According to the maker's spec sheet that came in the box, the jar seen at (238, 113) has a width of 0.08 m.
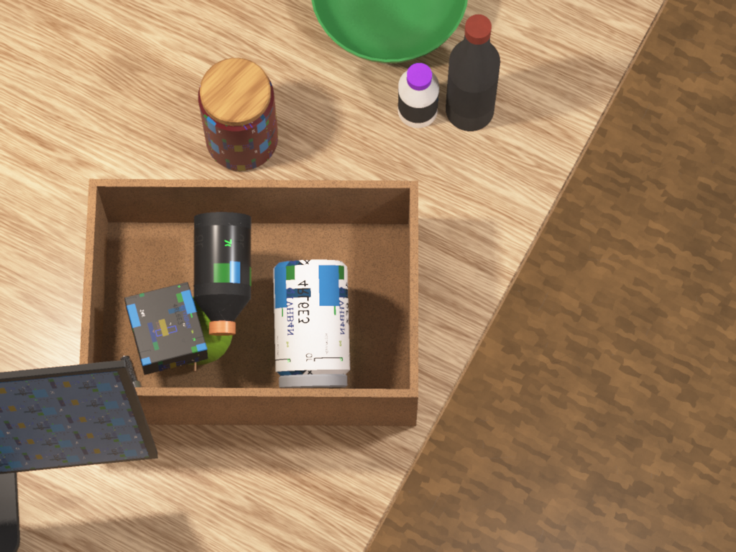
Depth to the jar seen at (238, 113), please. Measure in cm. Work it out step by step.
True span ≈ 8.0 cm (as stated)
Edge pixels: (202, 120), (274, 107)
Apparent span = √((274 - 202)² + (120 - 107)²) = 73 px
Focal length ≈ 2210 px
Distance = focal length × true span / apparent span = 2210 × 8.0 / 73 = 242.2 cm
